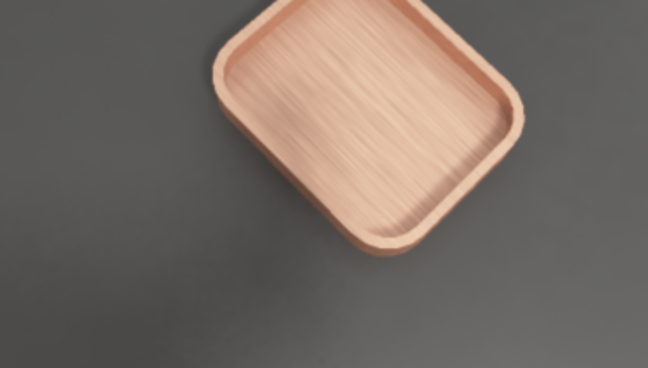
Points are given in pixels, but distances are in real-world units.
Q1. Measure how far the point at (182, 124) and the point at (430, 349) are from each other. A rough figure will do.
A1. about 11 centimetres

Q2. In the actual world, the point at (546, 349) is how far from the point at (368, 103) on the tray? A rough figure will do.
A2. about 10 centimetres

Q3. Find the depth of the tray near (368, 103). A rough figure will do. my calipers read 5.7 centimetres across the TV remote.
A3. about 30 centimetres

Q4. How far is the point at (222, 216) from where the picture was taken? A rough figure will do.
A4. about 29 centimetres

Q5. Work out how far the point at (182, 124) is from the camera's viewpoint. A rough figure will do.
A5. about 30 centimetres

